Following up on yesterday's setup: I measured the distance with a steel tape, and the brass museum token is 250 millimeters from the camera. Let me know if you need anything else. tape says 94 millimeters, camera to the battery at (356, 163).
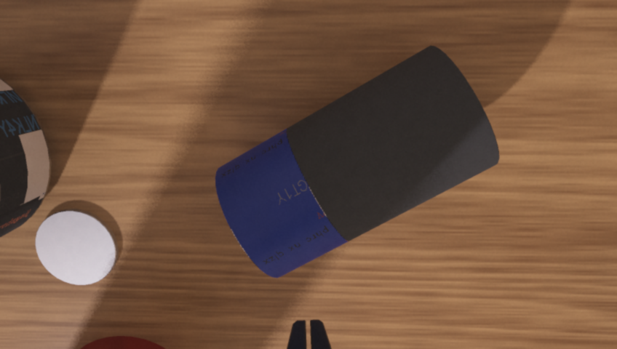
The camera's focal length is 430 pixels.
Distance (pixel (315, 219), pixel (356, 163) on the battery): 16 millimeters.
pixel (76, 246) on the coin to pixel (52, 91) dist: 48 millimeters.
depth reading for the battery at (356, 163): 94 millimeters.
